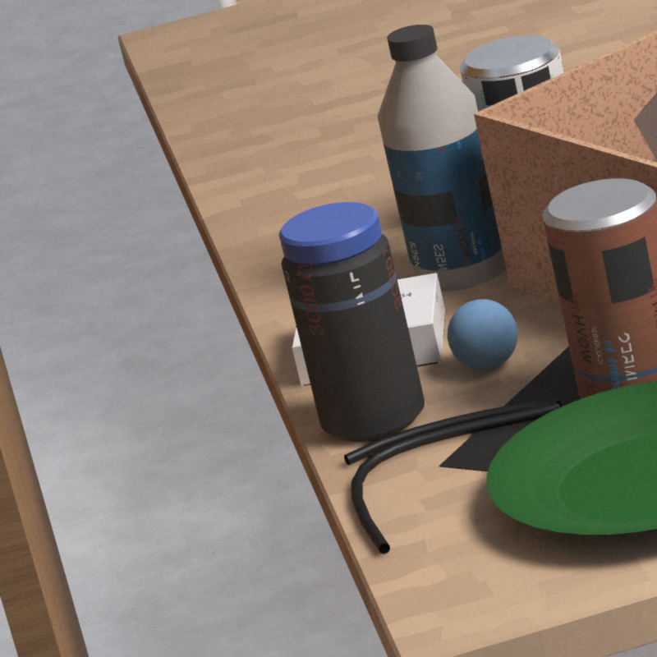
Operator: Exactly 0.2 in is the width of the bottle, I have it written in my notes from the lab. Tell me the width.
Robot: It looks closer to 0.2 ft, so I'd double-check that 0.2 in.
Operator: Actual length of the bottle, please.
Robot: approx. 0.6 ft
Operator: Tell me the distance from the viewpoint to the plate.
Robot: approx. 5.9 ft
